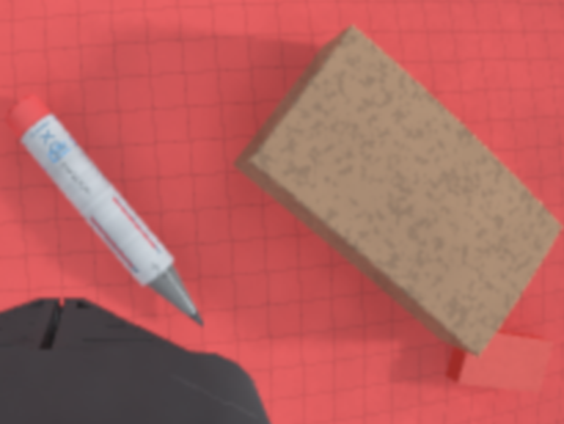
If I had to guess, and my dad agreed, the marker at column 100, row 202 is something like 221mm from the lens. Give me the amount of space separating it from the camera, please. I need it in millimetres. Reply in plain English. Measured from the camera, the marker at column 100, row 202 is 201mm away.
